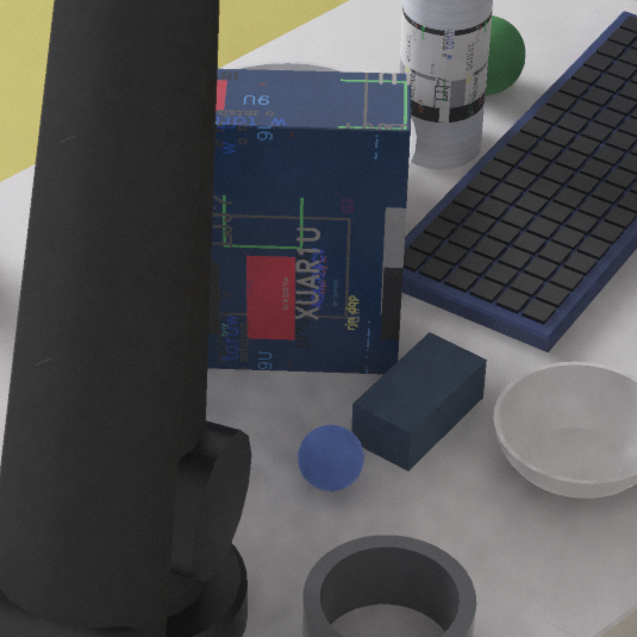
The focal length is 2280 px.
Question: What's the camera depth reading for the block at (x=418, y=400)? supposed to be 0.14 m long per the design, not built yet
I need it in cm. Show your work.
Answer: Actual size ≈ 8.9 cm
Opposite edges: (368, 449), (467, 352)
Size in the image = √((467 − 368)² + (449 − 352)²) = 139 px
Distance = focal length × actual size ÷ size in the image = 2280 × 8.9 ÷ 139 = 146.0 cm
